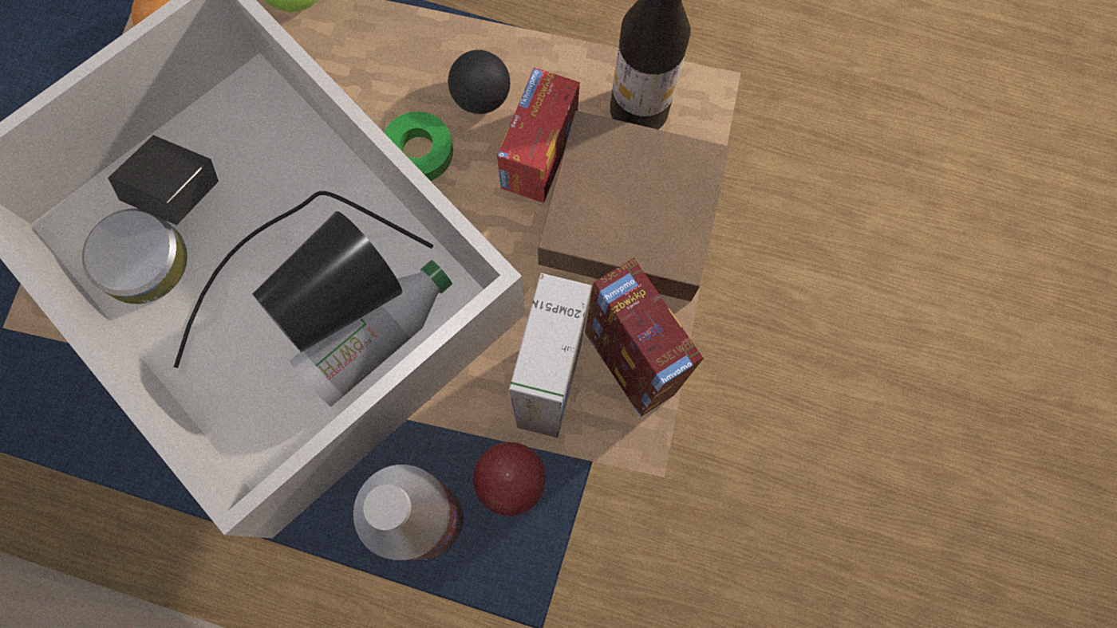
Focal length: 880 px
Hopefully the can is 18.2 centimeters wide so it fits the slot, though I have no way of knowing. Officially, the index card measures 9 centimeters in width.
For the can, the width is 8.9 centimeters.
